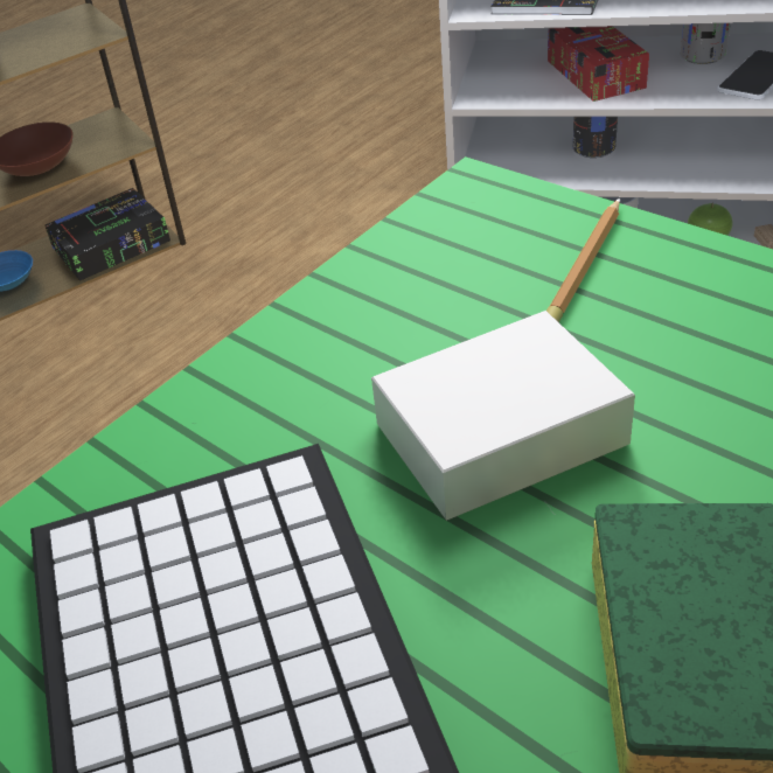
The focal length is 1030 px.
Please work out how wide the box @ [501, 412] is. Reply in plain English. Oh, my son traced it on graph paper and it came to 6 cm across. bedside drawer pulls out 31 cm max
The true width of the box @ [501, 412] is 6 cm.
